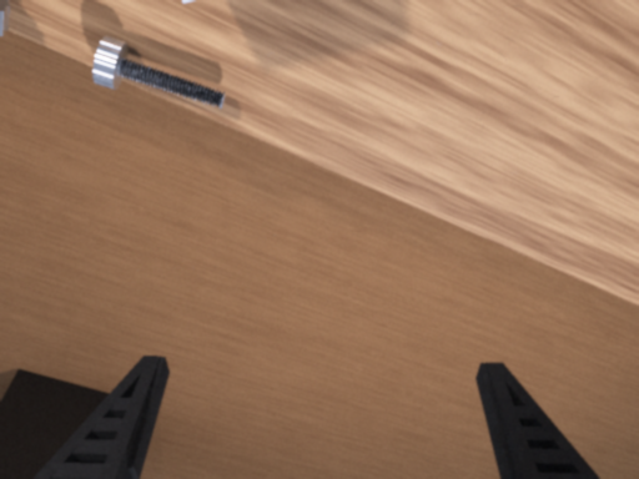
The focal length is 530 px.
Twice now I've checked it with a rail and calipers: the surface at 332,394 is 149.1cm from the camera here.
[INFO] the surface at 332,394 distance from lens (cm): 149.1
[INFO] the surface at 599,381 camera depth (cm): 142.7
